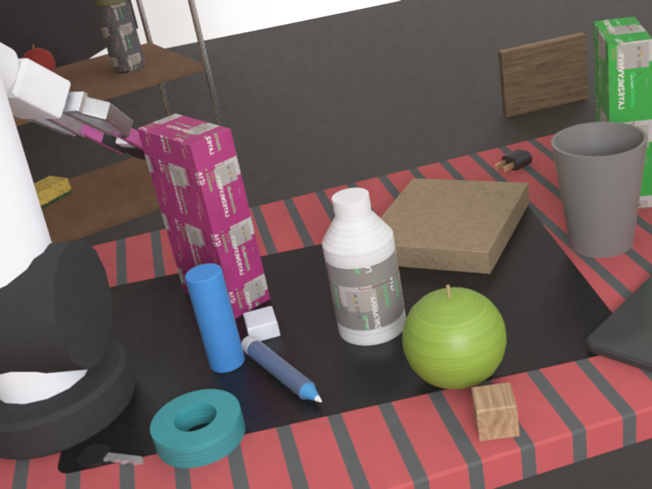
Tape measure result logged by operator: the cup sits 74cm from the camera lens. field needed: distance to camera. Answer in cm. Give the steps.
Depth = 74.0 cm, as given
So the depth is 74.0 cm.
